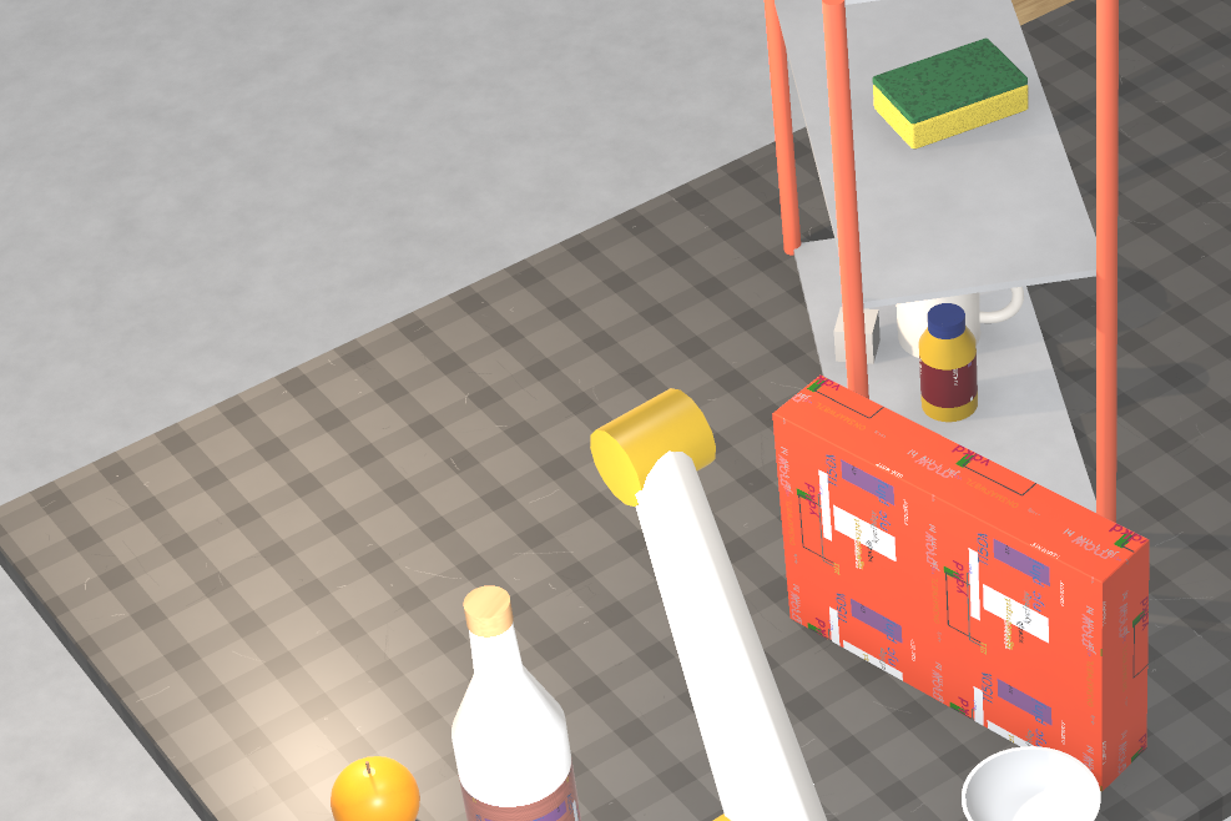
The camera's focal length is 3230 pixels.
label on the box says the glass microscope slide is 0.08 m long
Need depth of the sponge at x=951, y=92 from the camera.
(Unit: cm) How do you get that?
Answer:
Real size ≈ 11.0 cm
Opposite edges: (882, 117), (1018, 69)
Size in the image = √((1018 − 882)² + (117 − 69)²) = 144 px
Distance = focal length × real size / size in the image = 3230 × 11.0 / 144 = 246.7 cm
